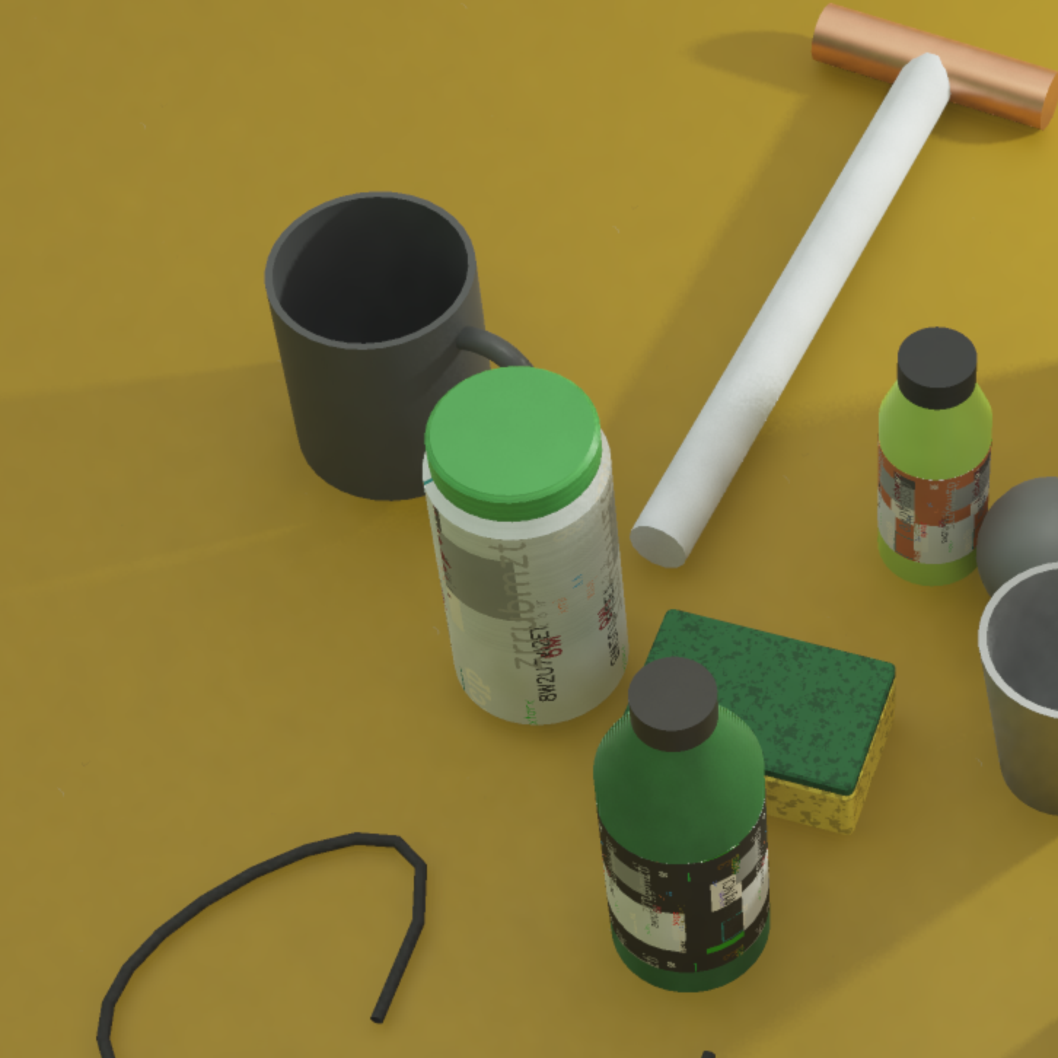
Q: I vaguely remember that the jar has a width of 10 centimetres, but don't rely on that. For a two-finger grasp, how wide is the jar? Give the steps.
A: Depth ~ 121.5 cm
Opposite edges: (436, 554), (617, 536)
Apparent span = sqrt((617 - 436)**2 + (554 - 536)**2) = 182 px
Focal length ~ 3320 px
Physical span = depth * apparent span / focal length = 121.5 * 182 / 3320 = 6.7 cm
